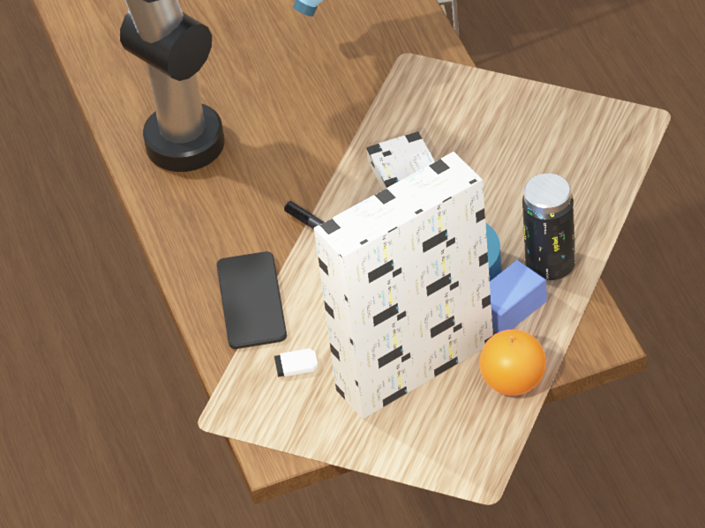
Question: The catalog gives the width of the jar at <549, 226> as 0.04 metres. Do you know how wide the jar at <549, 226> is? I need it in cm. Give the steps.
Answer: Real size ≈ 4.0 cm, as given
There's nothing to calculate: the width is 4.0 cm.
